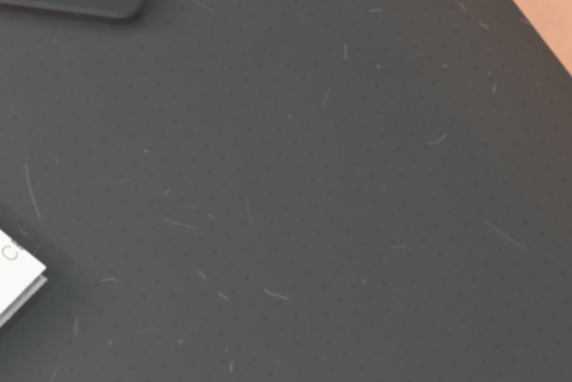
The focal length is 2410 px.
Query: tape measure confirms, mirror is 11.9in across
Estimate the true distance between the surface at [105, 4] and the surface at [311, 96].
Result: 3.5in
